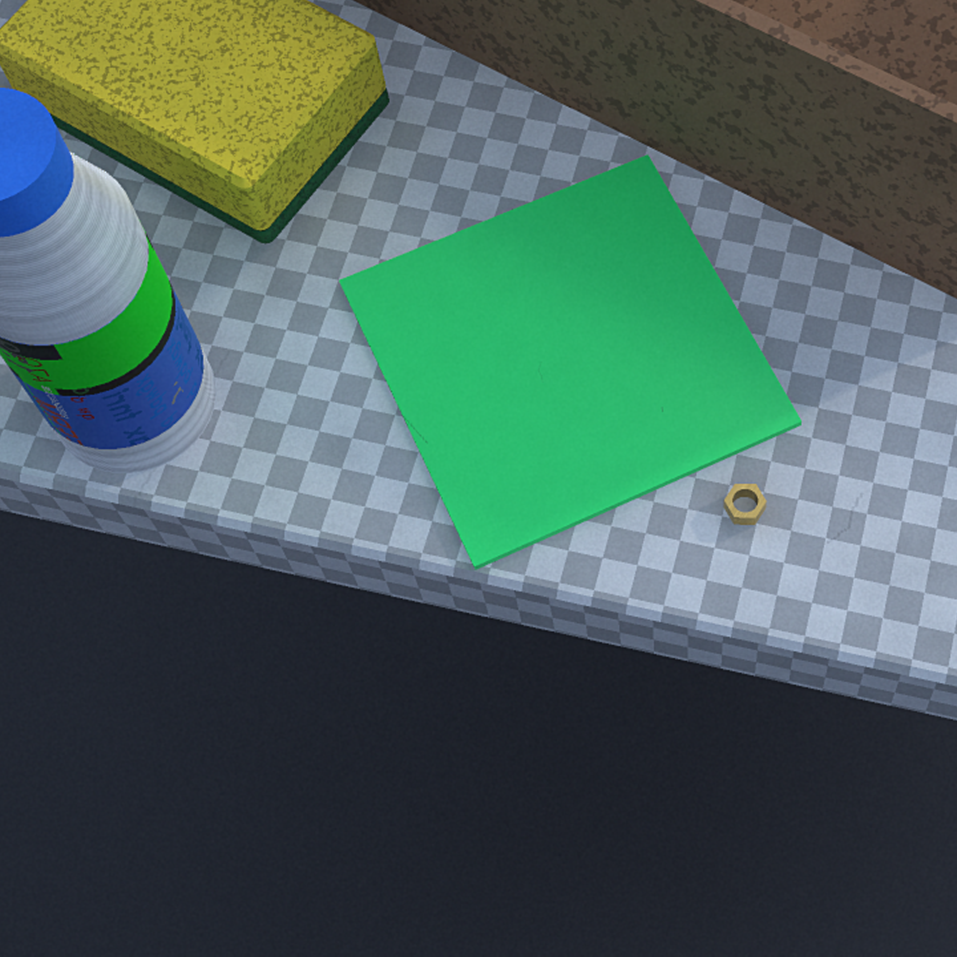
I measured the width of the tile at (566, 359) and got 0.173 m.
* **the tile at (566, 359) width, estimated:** 0.173 m
